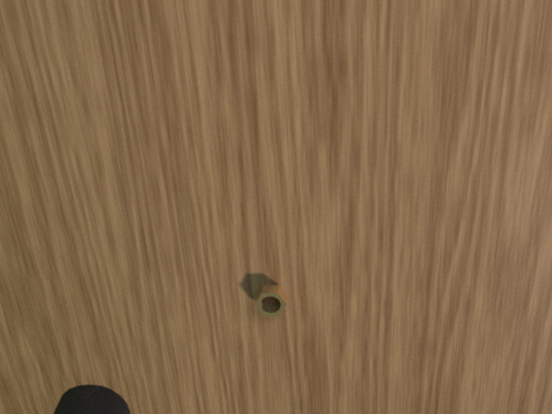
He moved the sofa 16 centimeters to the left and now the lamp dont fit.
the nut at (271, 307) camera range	21.9 centimeters
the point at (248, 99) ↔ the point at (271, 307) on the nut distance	7.4 centimeters
